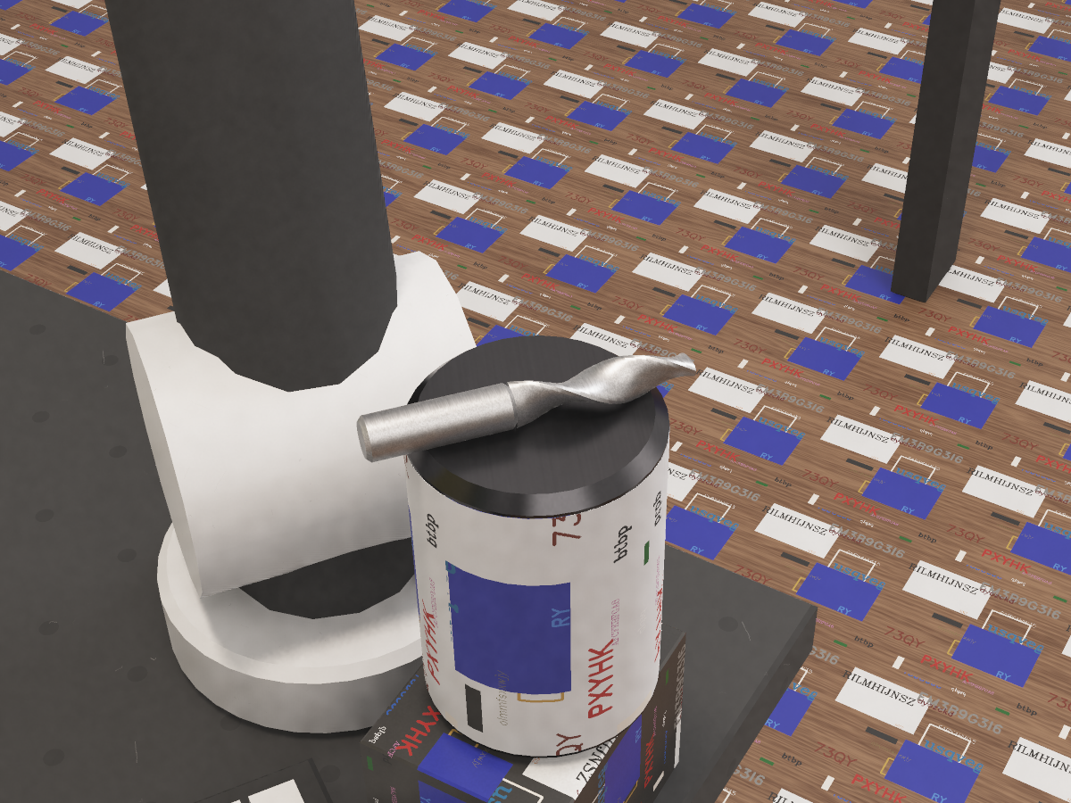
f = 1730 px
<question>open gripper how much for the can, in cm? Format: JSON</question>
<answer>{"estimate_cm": 7.2}</answer>
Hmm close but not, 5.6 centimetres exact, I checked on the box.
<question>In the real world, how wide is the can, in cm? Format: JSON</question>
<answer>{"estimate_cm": 5.6}</answer>
